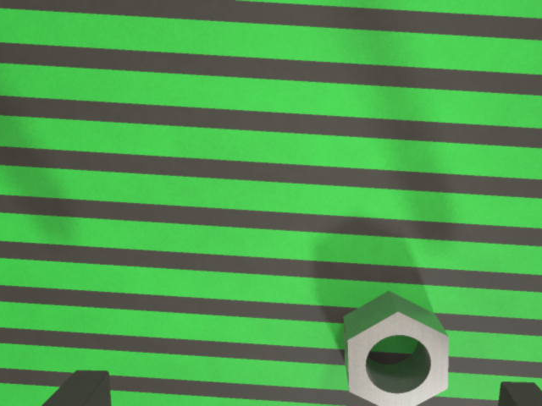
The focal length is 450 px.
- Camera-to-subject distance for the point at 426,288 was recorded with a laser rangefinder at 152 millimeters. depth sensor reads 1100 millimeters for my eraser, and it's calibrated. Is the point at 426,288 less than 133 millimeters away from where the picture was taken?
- No.
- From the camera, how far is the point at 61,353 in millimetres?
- 167 millimeters.
